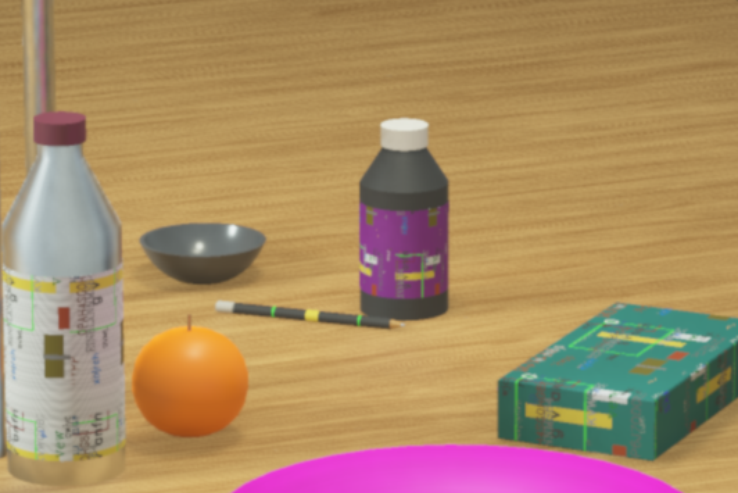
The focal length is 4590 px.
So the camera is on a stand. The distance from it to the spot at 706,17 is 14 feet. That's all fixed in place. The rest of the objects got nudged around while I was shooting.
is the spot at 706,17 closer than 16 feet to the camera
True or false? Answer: true
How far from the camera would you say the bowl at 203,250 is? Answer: The distance from the camera to the bowl at 203,250 is 11 feet.
